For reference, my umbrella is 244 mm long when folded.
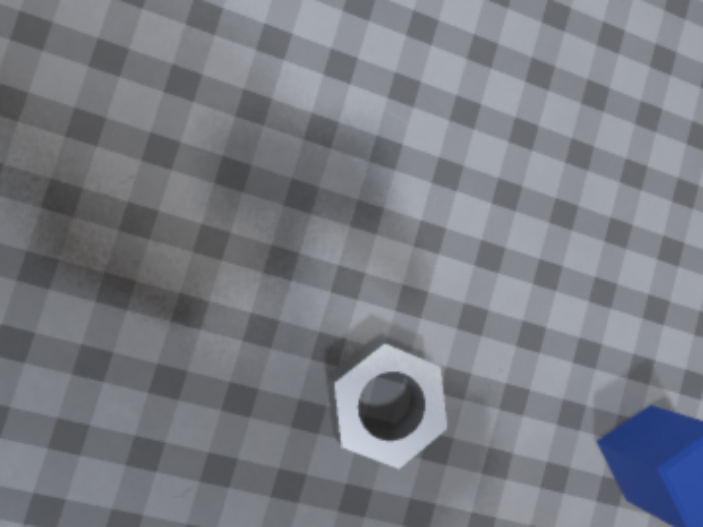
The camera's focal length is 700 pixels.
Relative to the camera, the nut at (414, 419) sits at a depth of 211 mm.
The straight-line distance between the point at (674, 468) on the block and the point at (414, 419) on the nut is 77 mm.
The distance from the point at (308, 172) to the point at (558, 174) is 85 mm.
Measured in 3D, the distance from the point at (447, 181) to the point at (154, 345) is 104 mm.
